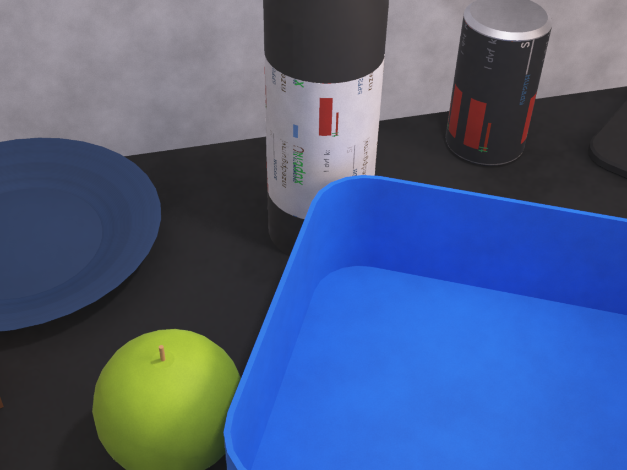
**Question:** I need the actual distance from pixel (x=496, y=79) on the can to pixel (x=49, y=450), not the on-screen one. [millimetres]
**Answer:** 404

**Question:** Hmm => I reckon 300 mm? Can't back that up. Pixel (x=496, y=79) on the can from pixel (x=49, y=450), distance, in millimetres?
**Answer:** 404

